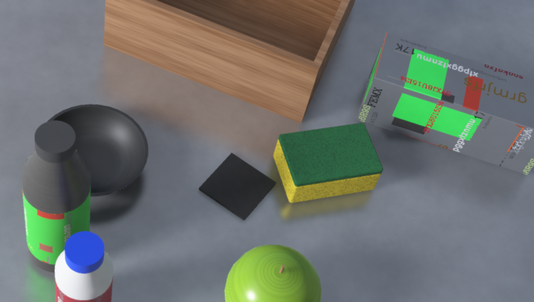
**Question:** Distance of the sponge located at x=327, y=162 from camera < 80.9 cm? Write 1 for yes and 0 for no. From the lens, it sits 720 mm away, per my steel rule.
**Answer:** 1

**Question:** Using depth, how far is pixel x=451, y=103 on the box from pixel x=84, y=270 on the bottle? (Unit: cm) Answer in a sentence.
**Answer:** Going straight from pixel x=451, y=103 on the box to pixel x=84, y=270 on the bottle covers 32.4 cm.

